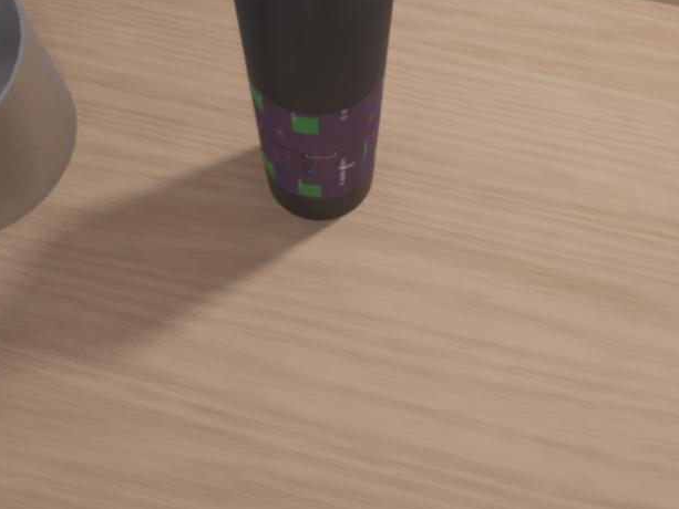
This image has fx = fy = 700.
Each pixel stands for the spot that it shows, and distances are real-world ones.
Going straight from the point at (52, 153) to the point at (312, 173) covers 8.5 inches.
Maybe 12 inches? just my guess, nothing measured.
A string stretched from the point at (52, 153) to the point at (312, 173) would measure 8.5 inches.
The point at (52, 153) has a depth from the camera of 21.7 inches.
